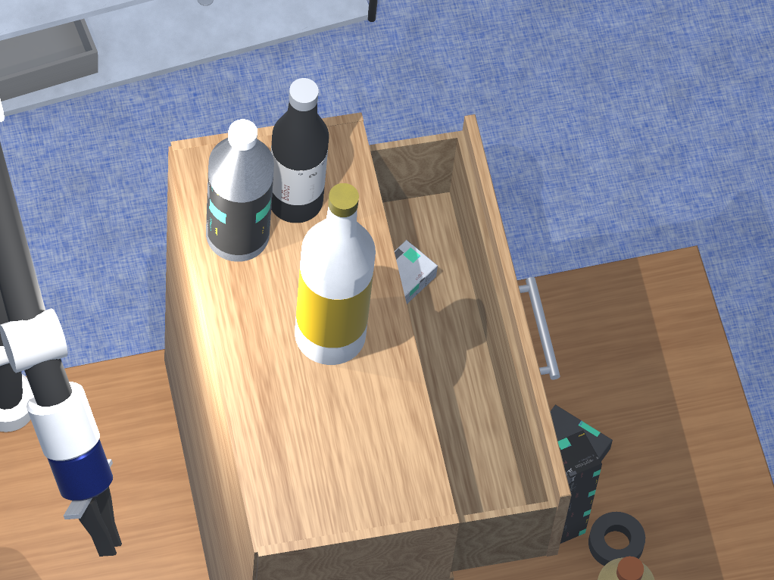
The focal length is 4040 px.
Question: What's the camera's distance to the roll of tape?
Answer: About 15.6 feet.

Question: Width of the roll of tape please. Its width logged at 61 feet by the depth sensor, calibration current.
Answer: It looks closer to 0.2 feet, so I'd double-check that 61 feet.

